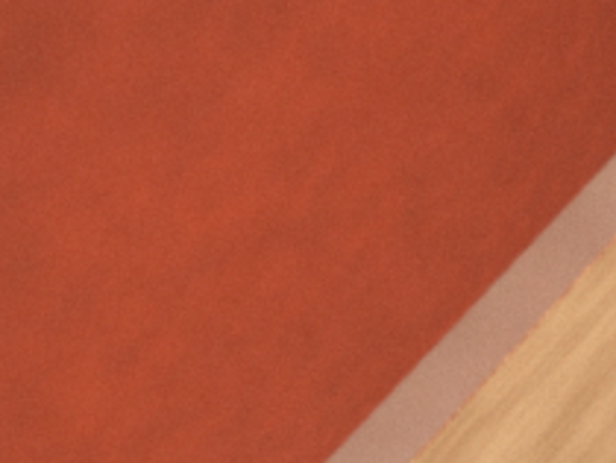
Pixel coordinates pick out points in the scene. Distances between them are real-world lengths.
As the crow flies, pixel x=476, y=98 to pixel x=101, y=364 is 0.471 m.
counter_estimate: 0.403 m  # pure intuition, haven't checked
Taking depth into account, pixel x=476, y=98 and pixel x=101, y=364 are 0.471 m apart.
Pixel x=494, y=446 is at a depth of 0.32 m.
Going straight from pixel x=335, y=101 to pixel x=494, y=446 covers 0.425 m.
